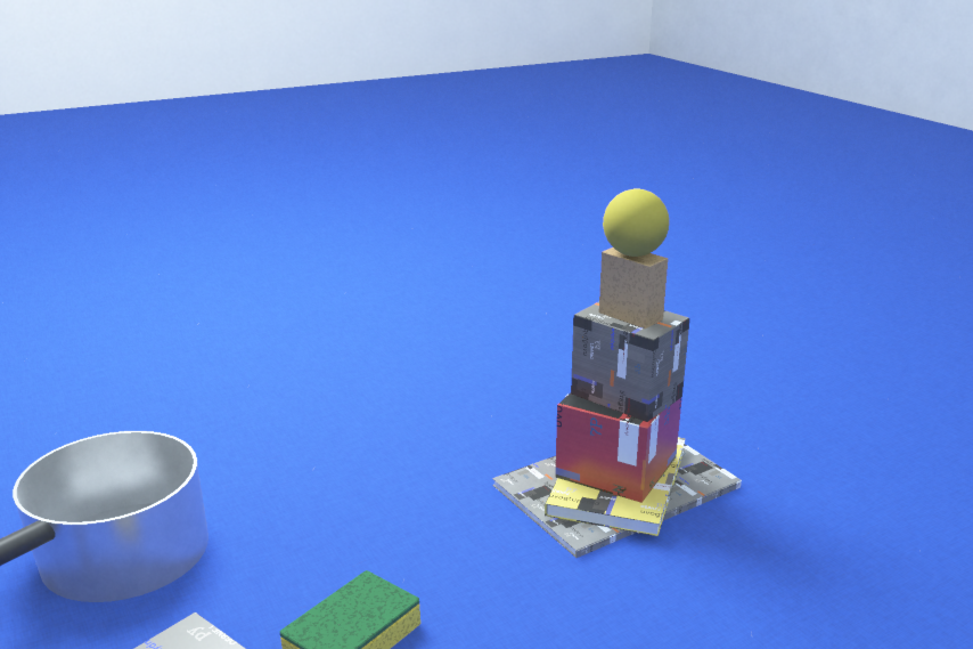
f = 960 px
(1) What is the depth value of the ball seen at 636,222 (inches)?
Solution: Approximately 36.8 inches
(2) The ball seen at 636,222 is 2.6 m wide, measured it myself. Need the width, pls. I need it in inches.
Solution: That 2.6 m doesn't fit this picture. I'd estimate 2.6 inches.
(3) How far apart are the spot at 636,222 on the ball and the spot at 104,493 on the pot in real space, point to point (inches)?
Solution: Approximately 25.4 inches
